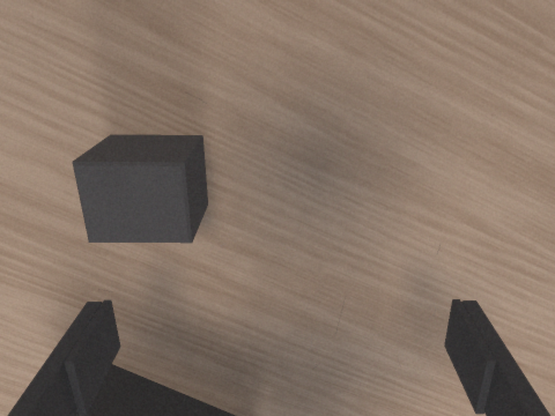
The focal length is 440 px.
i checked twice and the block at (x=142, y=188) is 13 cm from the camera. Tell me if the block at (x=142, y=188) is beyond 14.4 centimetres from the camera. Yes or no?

No.

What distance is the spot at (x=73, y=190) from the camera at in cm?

16.5 centimetres.

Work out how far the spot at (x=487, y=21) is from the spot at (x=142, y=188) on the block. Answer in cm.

11.8 centimetres.

